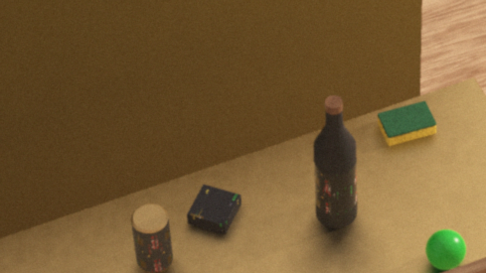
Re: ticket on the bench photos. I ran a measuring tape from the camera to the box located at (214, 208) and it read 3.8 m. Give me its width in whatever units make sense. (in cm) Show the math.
Depth = 380.0 cm, as given
Endpoints: (193, 203), (234, 215)
Apparent size = √((234 - 193)² + (215 - 203)²) = 43 px
Focal length ≈ 2240 px
True size = depth × apparent size / focal length = 380.0 × 43 / 2240 = 7.3 cm
